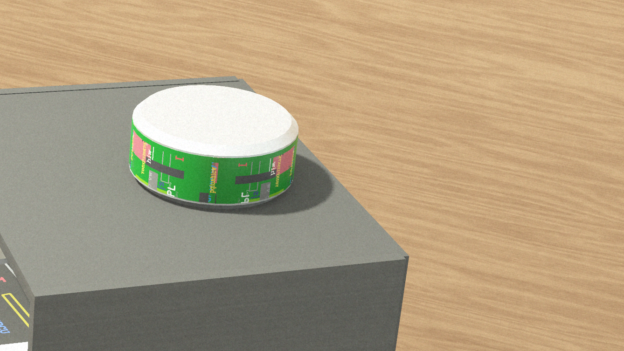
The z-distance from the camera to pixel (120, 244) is 34 inches.
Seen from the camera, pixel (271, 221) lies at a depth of 36 inches.
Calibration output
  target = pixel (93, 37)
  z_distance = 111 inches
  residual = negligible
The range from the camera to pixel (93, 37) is 111 inches.
